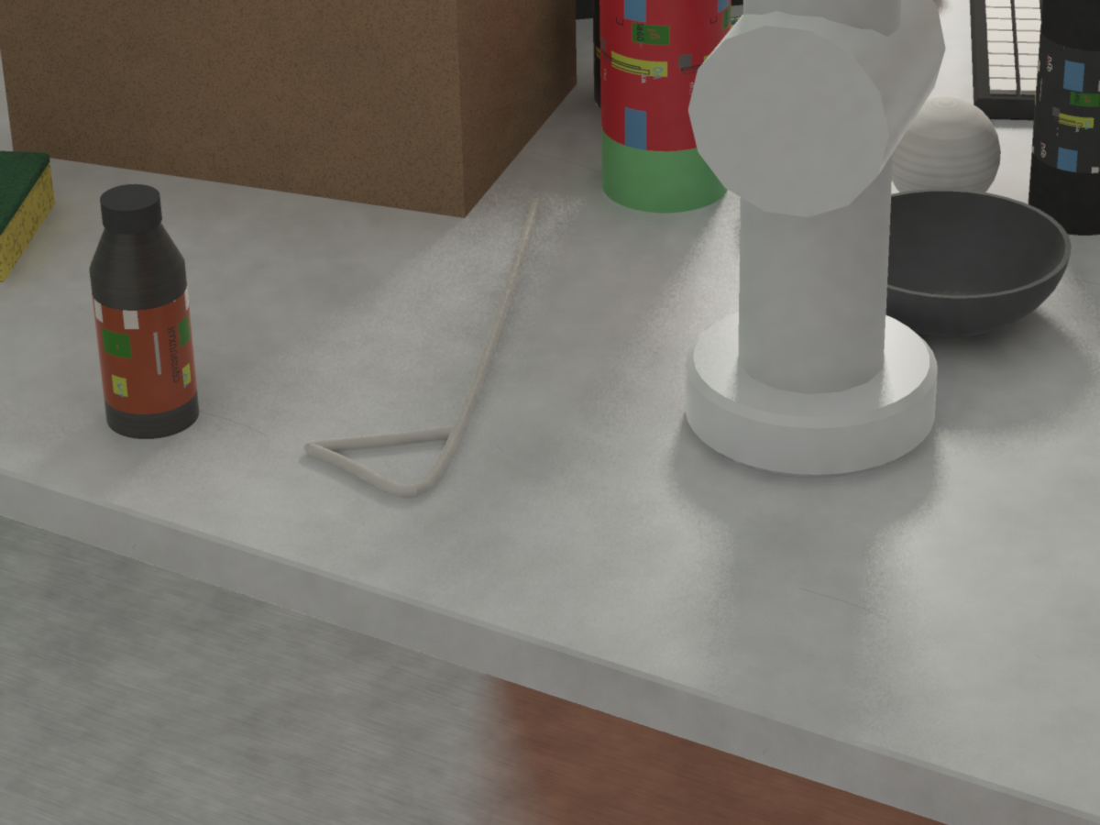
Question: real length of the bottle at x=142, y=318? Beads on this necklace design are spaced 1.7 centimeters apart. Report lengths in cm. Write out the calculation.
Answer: Depth ≈ 147.5 cm
Edges: (128, 184), (155, 438)
Size in the image = √((155 − 128)² + (438 − 184)²) = 255 px
Focal length ≈ 2900 px
Physical size = depth × size in the image / focal length = 147.5 × 255 / 2900 = 13.0 cm
